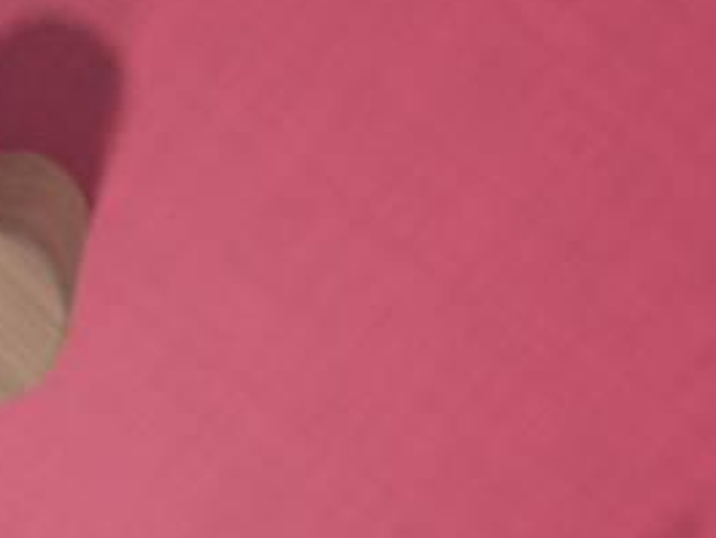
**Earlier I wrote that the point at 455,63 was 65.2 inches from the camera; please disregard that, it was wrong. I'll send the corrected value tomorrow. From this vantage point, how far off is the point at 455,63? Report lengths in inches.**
9.7 inches

